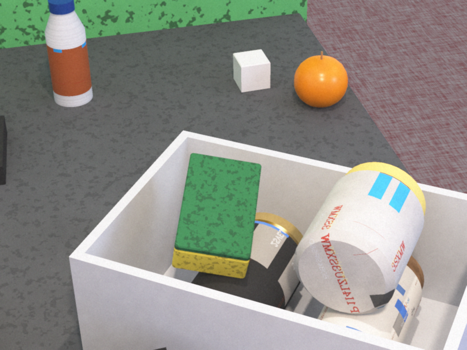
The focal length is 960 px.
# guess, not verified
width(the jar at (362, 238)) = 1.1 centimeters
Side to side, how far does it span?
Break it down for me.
Distance from the camera ≈ 74.3 cm
Edge pixels: (318, 211), (407, 263)
Apparent size = sqrt((407 - 318)^2 + (263 - 211)^2) = 103 px
Real size = distance from the camera * apparent size / focal length = 74.3 * 103 / 960 = 8.0 cm
